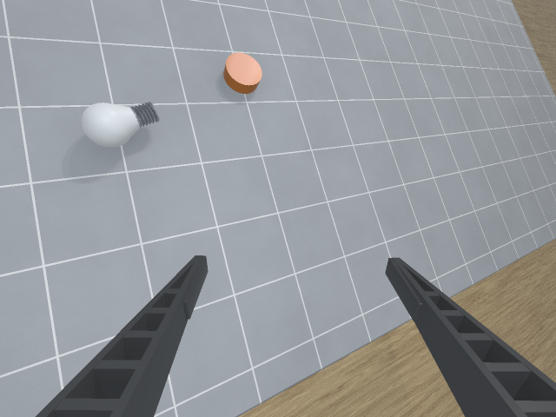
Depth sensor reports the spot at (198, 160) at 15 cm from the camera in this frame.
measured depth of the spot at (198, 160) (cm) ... 15
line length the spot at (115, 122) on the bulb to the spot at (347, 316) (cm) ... 16.7
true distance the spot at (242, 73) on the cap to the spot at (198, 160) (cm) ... 6.5
